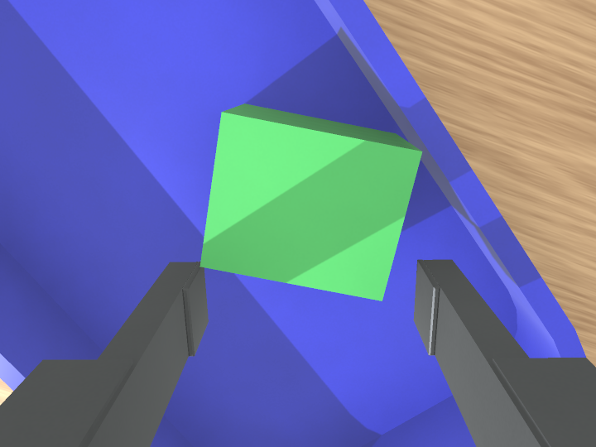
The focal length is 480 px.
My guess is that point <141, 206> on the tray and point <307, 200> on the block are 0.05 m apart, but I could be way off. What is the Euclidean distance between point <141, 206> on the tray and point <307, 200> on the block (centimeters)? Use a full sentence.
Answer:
Taking depth into account, point <141, 206> on the tray and point <307, 200> on the block are 8.5 cm apart.
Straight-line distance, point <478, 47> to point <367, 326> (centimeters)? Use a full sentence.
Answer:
The Euclidean distance from point <478, 47> to point <367, 326> measures 12.1 cm.
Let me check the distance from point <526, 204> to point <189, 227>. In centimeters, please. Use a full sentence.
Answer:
As the crow flies, point <526, 204> to point <189, 227> is 13.9 cm.
